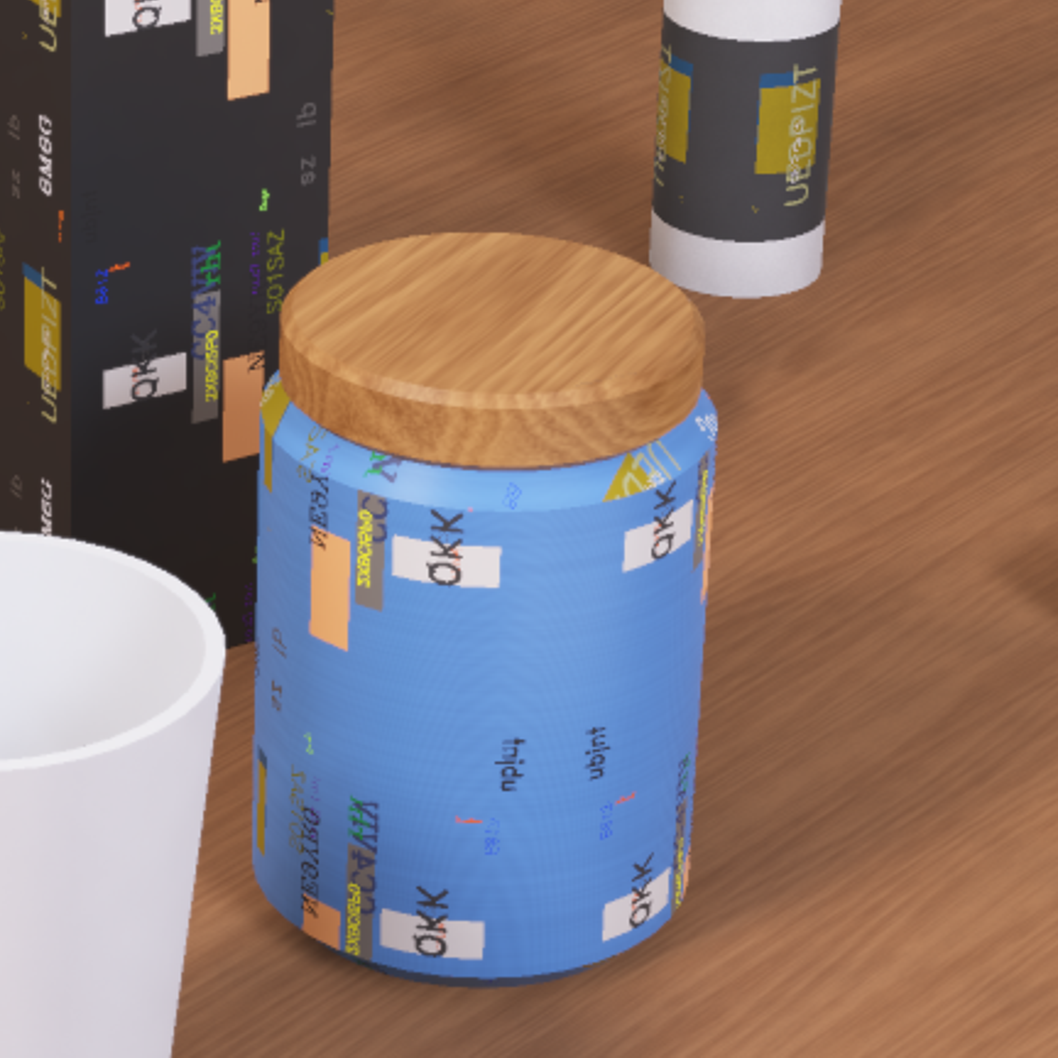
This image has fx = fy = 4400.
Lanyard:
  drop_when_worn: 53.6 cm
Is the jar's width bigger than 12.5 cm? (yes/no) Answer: No
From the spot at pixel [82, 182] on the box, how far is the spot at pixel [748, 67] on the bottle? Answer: About 26.6 cm
